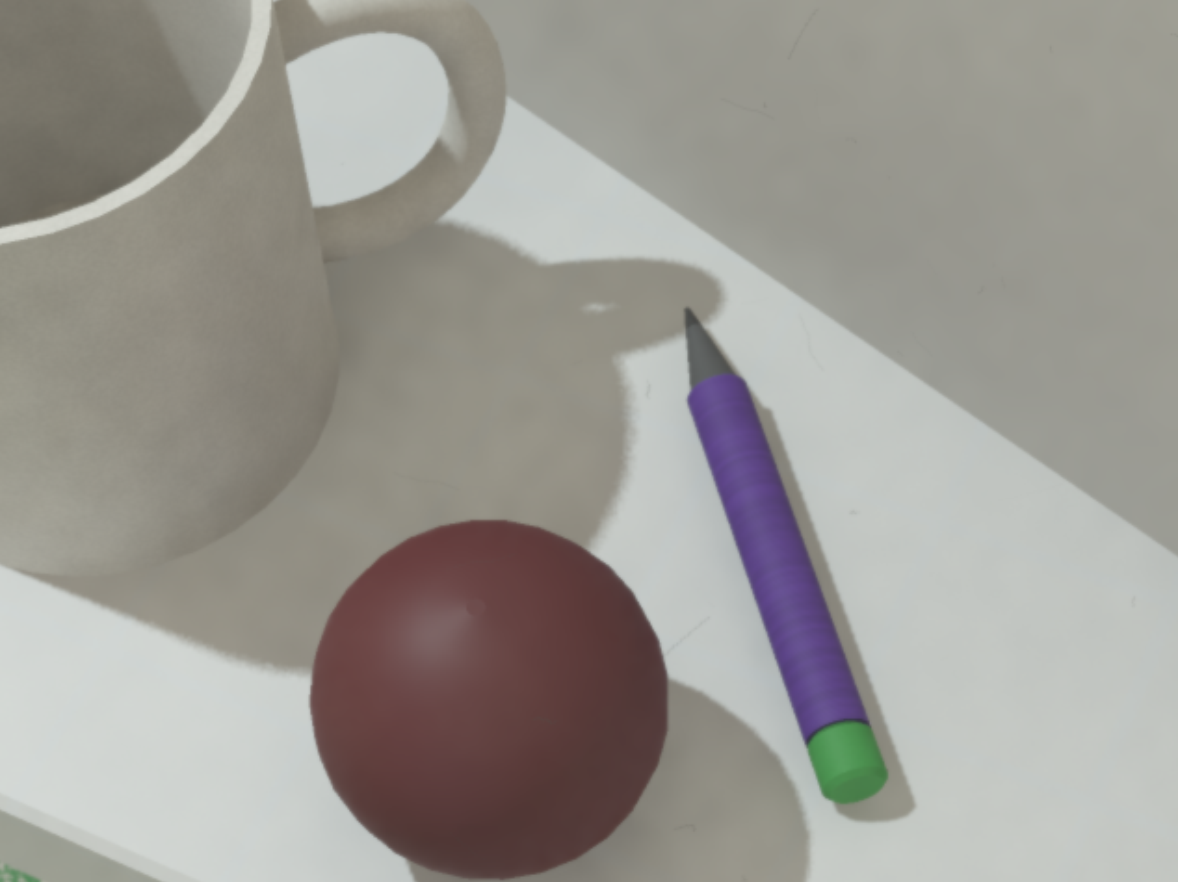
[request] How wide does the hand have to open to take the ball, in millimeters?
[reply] 53 mm.
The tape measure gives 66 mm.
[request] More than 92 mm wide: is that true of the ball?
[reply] No.
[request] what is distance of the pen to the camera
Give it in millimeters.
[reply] 551 mm.
